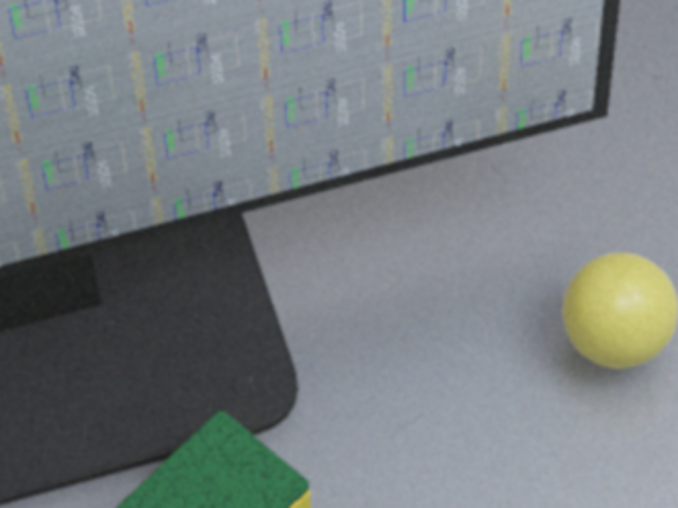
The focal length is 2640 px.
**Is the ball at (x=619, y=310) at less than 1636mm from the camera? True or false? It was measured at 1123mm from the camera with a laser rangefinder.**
True

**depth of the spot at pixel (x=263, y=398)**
The depth is 1147mm.

